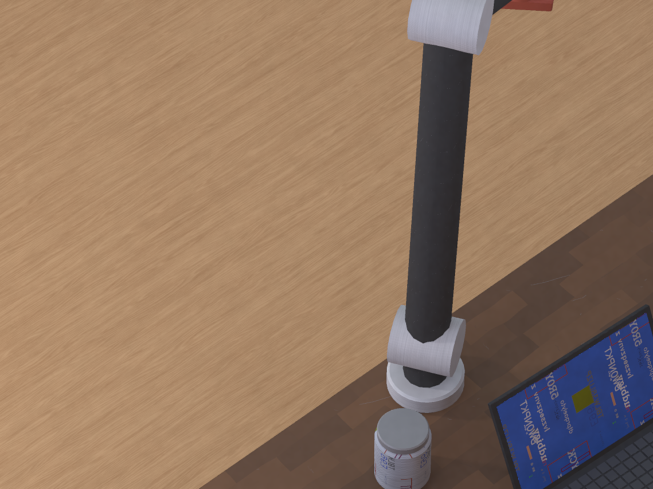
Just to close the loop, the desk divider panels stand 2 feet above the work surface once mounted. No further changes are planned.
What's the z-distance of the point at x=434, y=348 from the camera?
15.8 feet
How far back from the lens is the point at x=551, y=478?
15.8 feet
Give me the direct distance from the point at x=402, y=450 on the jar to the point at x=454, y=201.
1.3 feet
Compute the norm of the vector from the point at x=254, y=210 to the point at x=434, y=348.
4.5 feet
